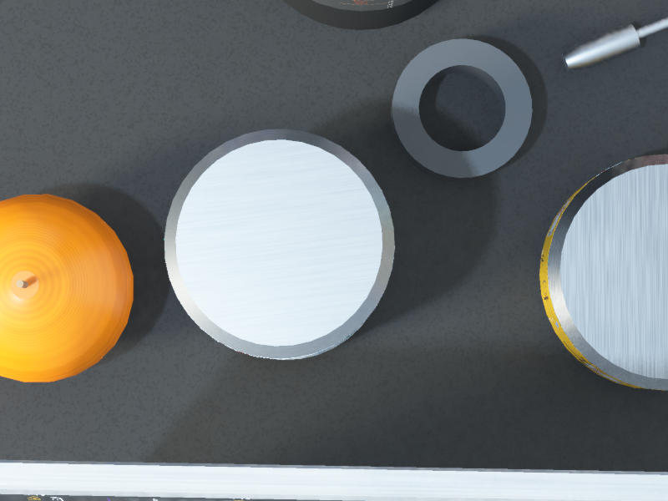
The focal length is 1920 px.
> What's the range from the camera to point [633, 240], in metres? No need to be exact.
I'd say 0.69 metres.
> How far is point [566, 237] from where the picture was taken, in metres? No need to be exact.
0.69 metres or so.
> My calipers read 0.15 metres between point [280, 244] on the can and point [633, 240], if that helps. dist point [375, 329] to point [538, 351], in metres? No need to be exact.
It comes to 0.06 metres.
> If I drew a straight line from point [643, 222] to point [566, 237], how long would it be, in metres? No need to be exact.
It comes to 0.03 metres.
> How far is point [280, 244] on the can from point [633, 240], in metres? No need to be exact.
0.15 metres, going by the figure you gave.
